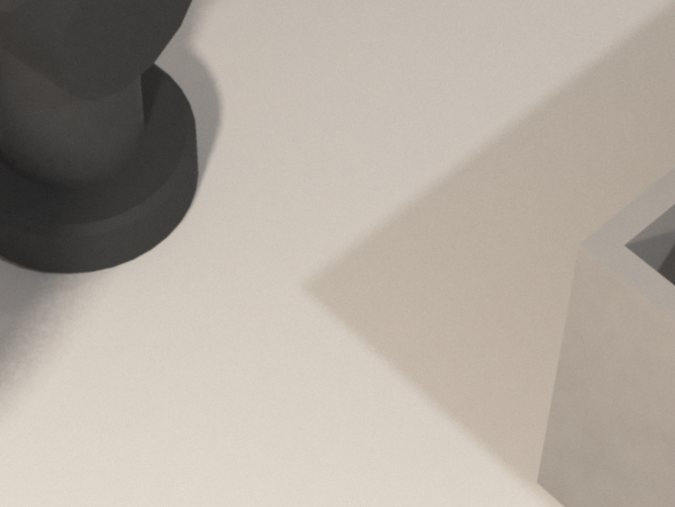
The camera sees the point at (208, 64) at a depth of 108.6 cm.
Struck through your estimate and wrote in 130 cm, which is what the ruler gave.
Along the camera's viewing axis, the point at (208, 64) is 130 cm out.
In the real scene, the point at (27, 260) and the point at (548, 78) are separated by 31.8 cm, point to point.
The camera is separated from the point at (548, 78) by 129.8 cm.
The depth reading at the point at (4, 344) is 118.5 cm.
